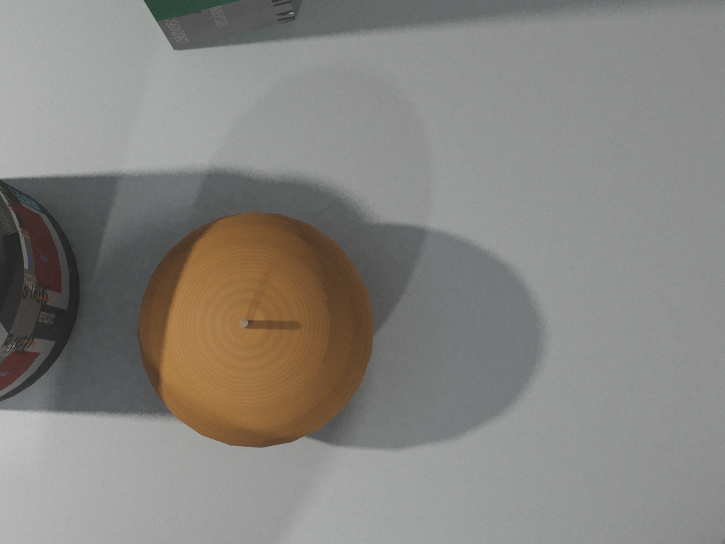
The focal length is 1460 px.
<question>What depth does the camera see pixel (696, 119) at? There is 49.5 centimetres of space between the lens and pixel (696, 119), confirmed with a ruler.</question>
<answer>That's given as 49.5 centimetres.</answer>
